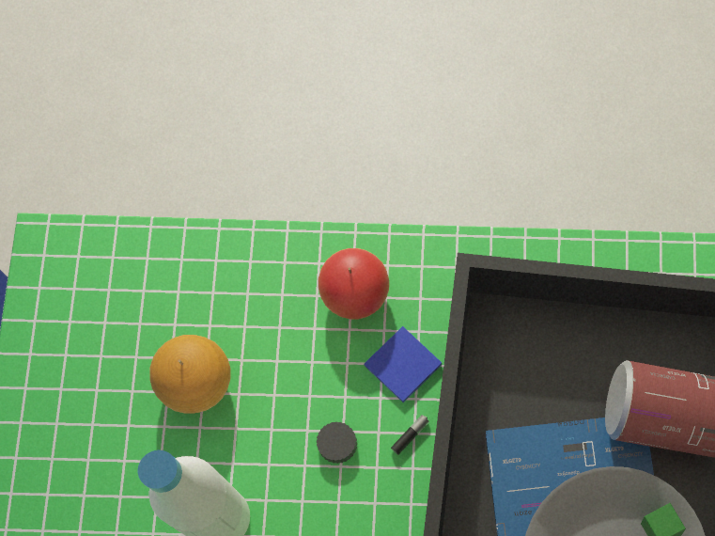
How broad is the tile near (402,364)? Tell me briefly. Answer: The span of the tile near (402,364) from edge to edge is 0.053 metres.
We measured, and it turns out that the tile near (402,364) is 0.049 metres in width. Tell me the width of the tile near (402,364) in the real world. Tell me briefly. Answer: In reality, the tile near (402,364) is 0.049 metres wide.
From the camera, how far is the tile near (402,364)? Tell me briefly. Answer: Seen from the camera, the tile near (402,364) lies at a depth of 1.119 metres.
